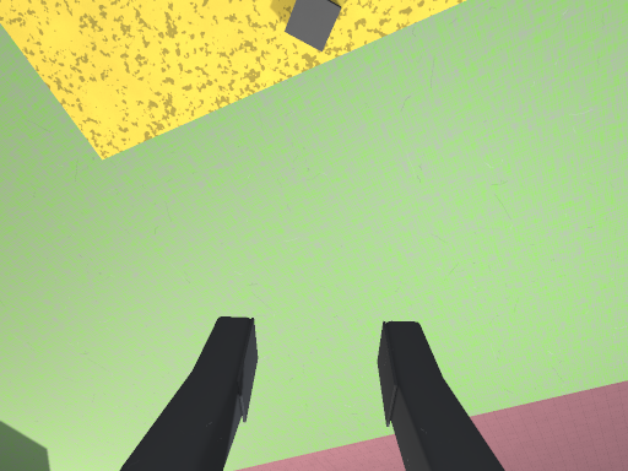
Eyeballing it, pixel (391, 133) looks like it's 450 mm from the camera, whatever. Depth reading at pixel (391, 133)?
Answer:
~324 mm
